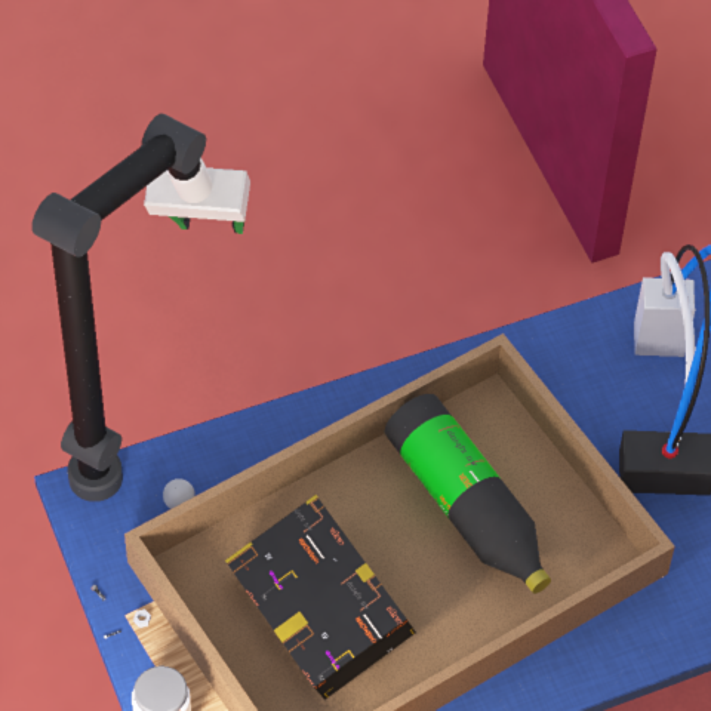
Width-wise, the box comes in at 0.5 feet.
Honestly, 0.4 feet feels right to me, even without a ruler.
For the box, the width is 0.5 feet.
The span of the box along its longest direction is 0.7 feet.
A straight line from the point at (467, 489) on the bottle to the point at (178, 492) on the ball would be 1.3 feet long.
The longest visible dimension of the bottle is 1 foot.
